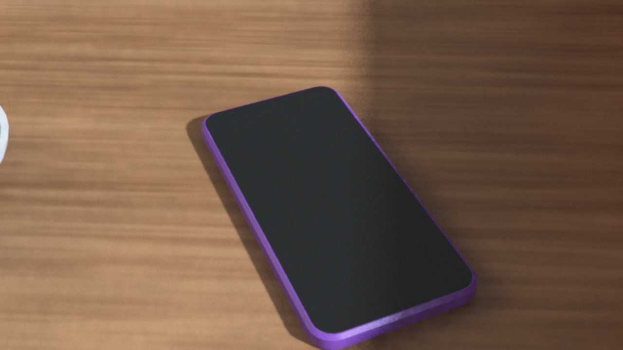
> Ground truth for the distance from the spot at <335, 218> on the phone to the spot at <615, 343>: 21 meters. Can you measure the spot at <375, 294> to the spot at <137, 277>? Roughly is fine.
0.09 meters
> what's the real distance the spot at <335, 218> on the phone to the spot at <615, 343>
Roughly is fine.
About 0.11 meters, going by the photo. Is 21 meters a typo?
